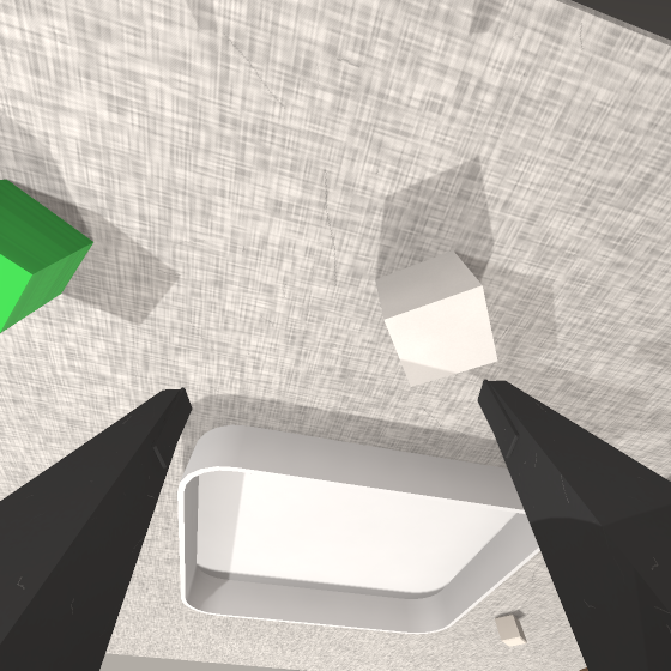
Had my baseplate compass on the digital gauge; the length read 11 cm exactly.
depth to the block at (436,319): 14.5 cm
